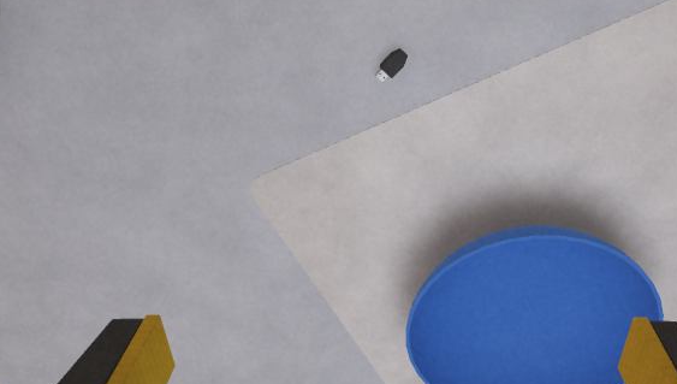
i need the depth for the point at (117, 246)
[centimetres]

47.9 centimeters.

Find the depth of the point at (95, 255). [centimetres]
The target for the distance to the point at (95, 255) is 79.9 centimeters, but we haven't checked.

48.8 centimeters.

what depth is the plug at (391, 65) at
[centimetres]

36 centimeters.

